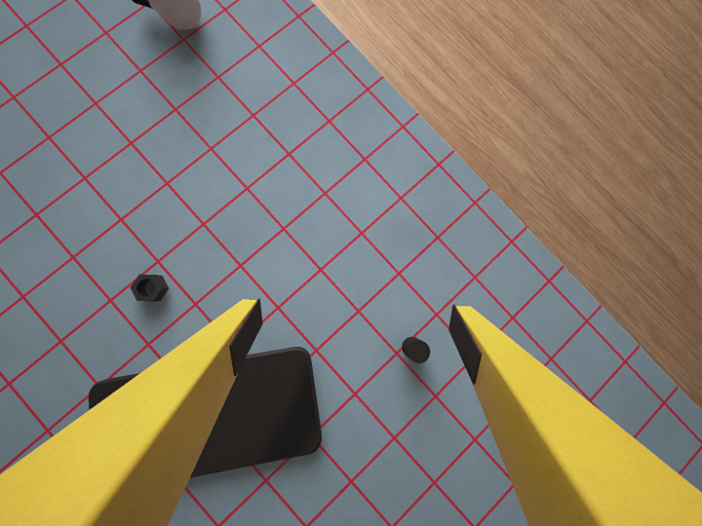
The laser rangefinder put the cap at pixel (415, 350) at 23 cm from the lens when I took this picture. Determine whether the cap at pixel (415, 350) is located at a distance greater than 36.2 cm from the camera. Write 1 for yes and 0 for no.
0
